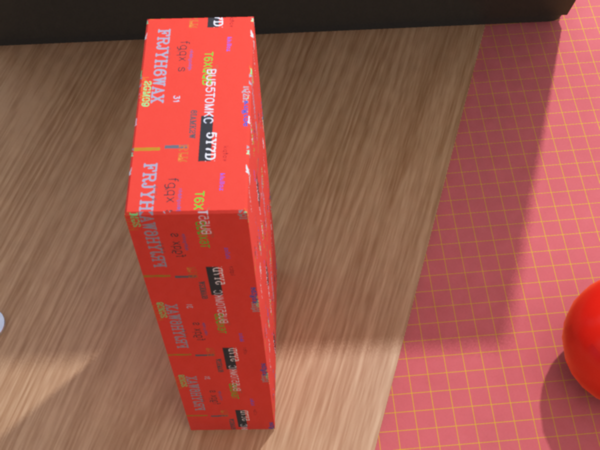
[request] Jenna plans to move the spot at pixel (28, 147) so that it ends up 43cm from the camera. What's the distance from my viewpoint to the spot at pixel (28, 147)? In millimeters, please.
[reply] Measured from the camera, the spot at pixel (28, 147) is 551 millimetres away.
